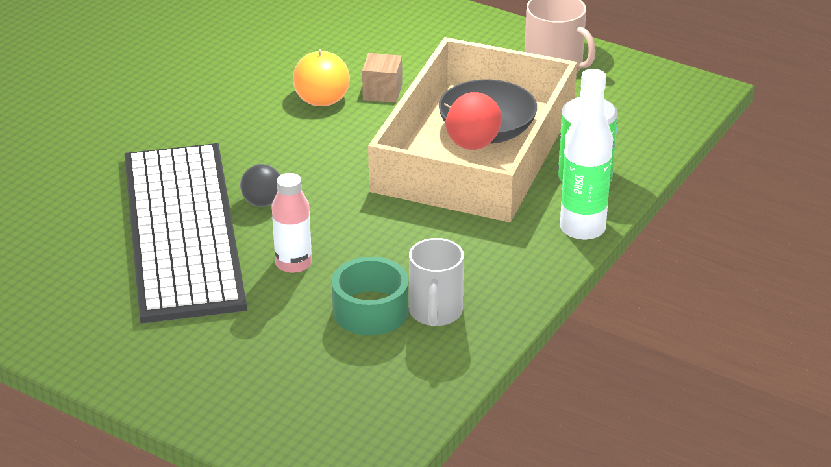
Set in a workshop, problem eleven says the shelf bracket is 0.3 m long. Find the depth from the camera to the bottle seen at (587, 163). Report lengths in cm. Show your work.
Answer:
Real span ~ 5.9 cm
Edges: (564, 152), (611, 155)
Apparent span = sqrt((611 - 564)**2 + (155 - 152)**2) = 47 px
Focal length ~ 1690 px
Distance = focal length * real span / apparent span = 1690 * 5.9 / 47 = 212.1 cm
